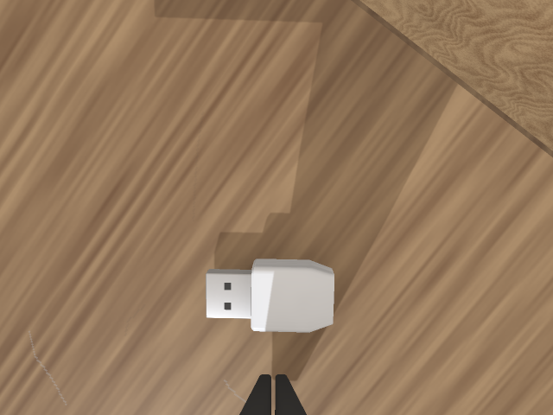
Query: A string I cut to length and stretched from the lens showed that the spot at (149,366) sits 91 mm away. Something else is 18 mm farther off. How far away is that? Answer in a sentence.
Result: That would be 109 mm.
